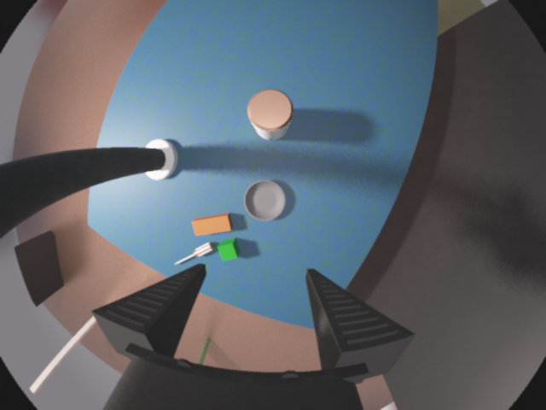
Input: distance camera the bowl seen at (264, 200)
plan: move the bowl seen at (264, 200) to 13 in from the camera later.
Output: 16 in.
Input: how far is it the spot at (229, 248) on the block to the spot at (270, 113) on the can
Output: 11 in.
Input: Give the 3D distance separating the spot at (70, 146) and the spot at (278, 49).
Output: 80 in.
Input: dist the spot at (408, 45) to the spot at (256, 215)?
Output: 24 in.
